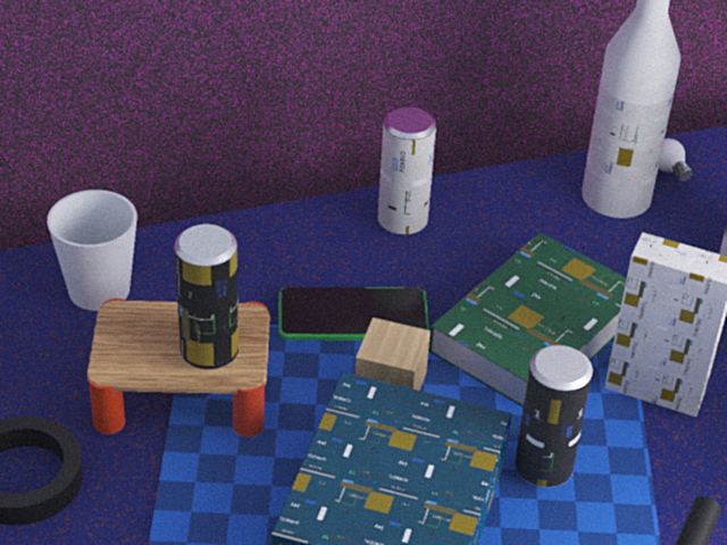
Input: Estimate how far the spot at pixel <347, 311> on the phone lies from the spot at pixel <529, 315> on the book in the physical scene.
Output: 0.18 m
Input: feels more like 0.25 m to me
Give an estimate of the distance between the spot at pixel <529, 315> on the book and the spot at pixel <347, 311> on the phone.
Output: 0.18 m
